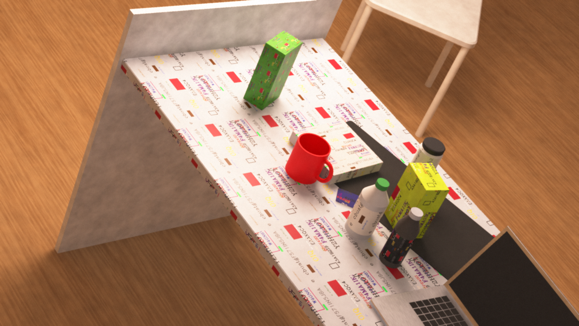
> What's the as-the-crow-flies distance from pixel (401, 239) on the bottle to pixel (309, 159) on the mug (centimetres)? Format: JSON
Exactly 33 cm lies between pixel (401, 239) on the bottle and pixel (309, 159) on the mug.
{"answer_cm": 33}
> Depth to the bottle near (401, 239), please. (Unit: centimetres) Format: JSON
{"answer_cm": 282}
